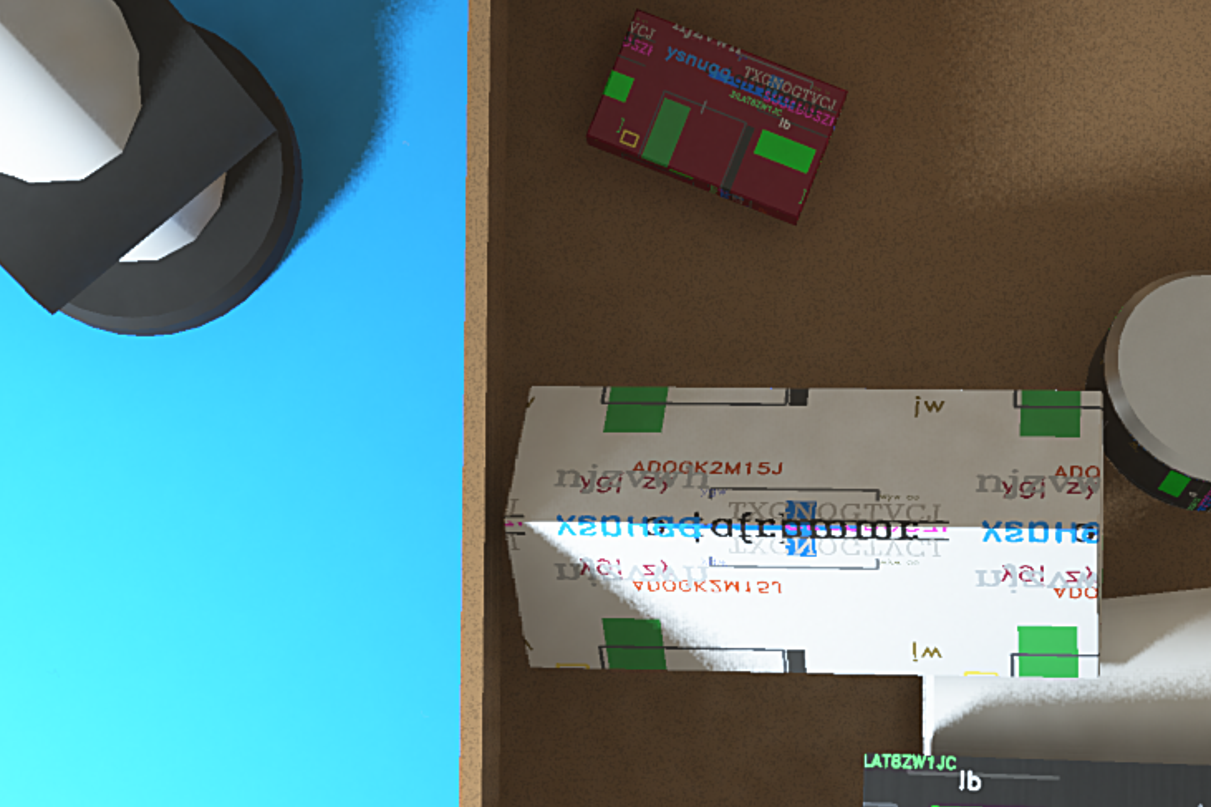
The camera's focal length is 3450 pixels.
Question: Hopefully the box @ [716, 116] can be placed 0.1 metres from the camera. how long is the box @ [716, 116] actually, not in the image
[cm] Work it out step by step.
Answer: Depth ~ 127.2 cm
Endpoints: (609, 75), (822, 158)
Span in pixels = sqrt((822 - 609)**2 + (158 - 75)**2) = 229 px
Real span = depth * span in pixels / focal length = 127.2 * 229 / 3450 = 8.4 cm
